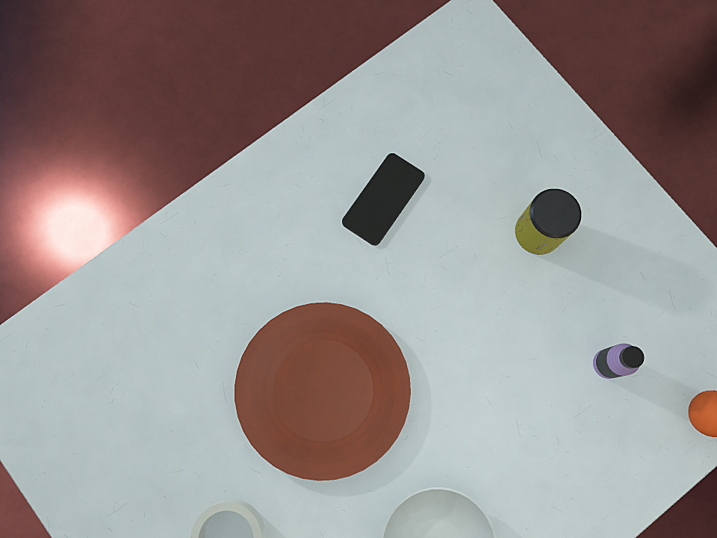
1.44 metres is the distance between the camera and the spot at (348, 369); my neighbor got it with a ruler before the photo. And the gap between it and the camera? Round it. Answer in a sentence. It's 1.44 metres.
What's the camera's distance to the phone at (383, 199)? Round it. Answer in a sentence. The depth is 1.51 metres.
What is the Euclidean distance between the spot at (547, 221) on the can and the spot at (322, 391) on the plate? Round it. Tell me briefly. Straight line: 0.52 metres.
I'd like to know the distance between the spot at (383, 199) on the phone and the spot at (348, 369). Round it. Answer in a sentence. It comes to 0.34 metres.
